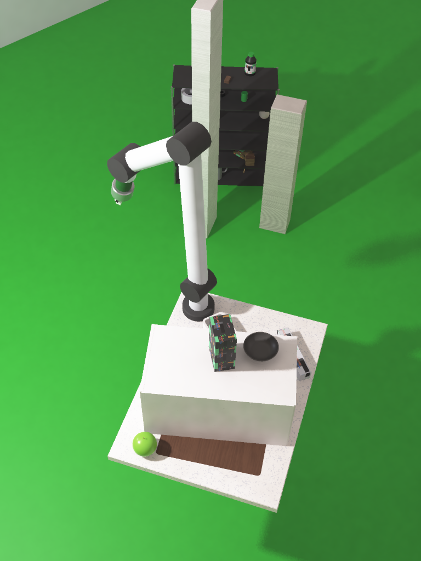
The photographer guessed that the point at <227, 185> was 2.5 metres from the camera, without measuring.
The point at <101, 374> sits 3.41 metres from the camera.
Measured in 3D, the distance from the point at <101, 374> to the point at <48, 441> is 0.4 metres.
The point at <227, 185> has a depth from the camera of 4.26 metres.
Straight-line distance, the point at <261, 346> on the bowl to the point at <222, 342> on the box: 0.22 metres.
